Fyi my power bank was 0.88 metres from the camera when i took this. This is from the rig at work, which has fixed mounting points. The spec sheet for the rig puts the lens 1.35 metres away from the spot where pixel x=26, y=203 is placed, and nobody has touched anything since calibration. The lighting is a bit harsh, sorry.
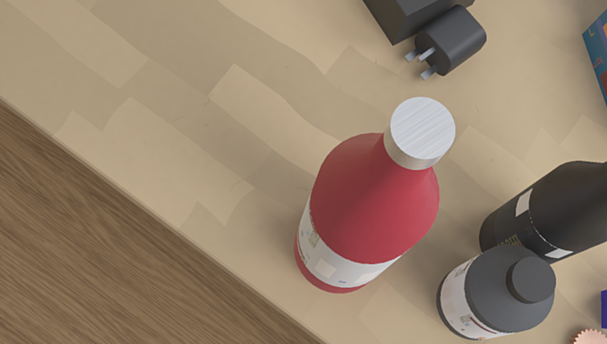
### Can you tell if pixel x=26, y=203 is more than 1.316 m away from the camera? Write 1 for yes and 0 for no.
1

